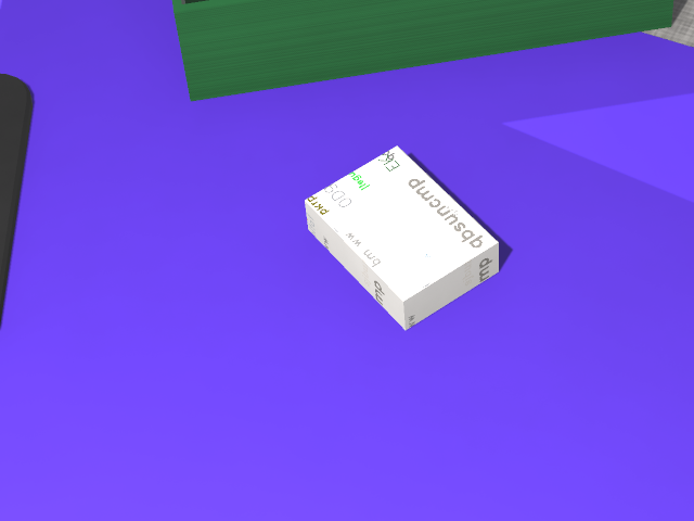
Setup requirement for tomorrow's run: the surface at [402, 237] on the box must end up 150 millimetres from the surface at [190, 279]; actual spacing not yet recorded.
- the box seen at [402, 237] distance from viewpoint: 1063 millimetres
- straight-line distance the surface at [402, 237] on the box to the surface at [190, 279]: 125 millimetres
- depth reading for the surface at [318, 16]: 1139 millimetres
